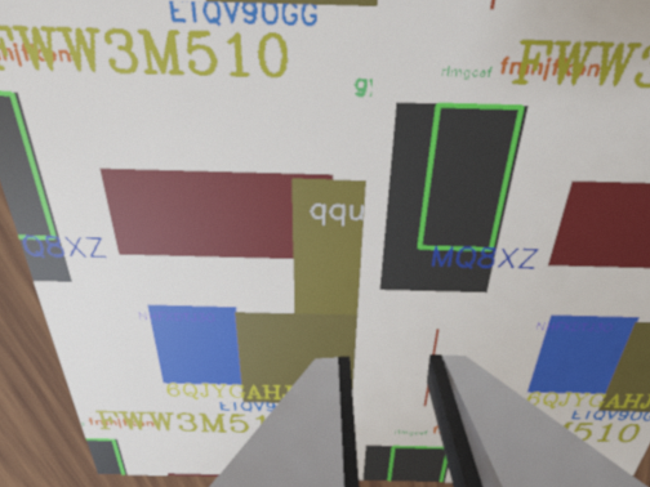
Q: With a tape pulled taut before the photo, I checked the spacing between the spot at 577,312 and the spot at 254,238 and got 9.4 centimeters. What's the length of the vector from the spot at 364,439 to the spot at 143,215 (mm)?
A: 104
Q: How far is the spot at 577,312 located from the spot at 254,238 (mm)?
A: 94
